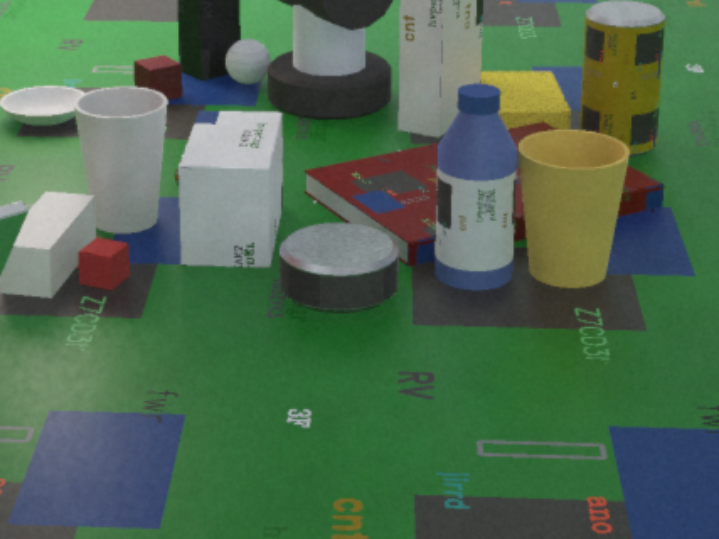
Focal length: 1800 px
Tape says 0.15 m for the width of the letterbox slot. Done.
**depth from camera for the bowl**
1.65 m

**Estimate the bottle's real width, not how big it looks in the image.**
0.05 m

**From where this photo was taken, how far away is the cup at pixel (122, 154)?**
1.36 m

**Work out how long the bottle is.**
0.15 m

